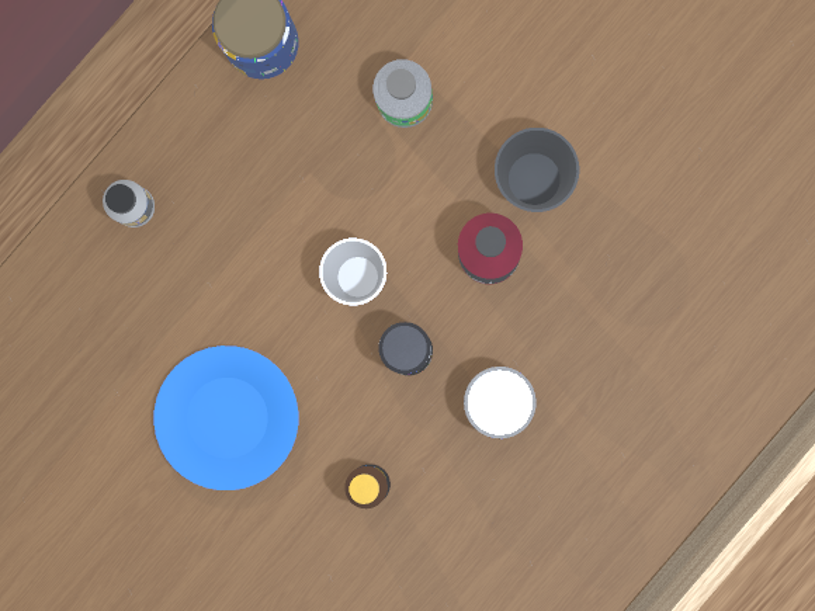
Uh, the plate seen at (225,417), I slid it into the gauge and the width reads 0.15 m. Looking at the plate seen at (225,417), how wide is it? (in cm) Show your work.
Real span = 15.0 cm, as given
So the width is 15.0 cm.
